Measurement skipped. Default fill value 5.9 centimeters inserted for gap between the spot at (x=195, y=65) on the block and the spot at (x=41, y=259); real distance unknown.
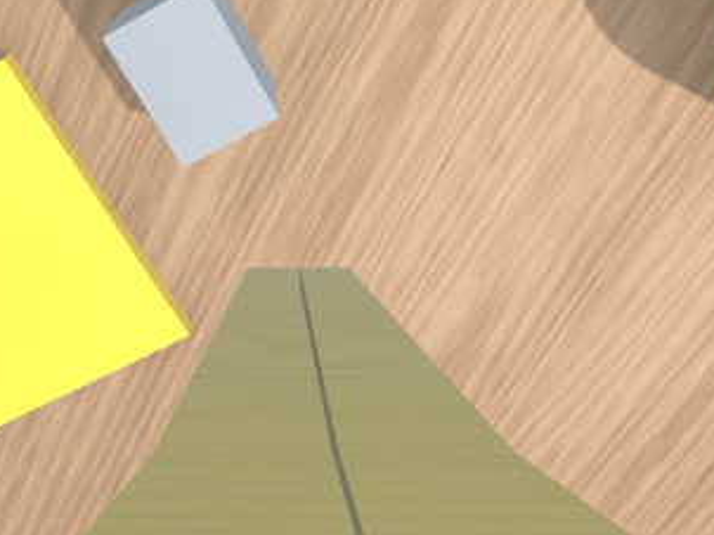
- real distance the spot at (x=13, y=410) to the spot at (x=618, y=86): 21.4 centimeters
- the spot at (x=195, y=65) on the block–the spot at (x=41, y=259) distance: 8.9 centimeters
